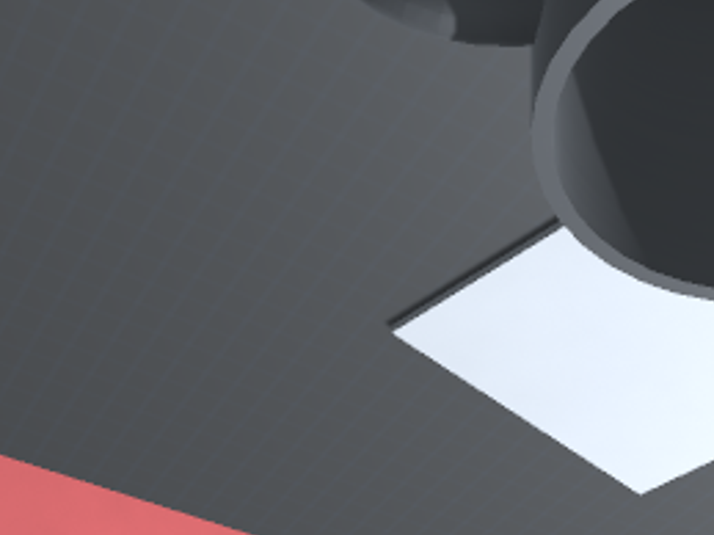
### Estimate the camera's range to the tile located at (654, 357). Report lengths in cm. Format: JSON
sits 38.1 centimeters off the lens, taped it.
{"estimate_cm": 38.1}

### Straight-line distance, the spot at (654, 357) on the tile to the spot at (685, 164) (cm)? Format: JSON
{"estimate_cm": 15.5}

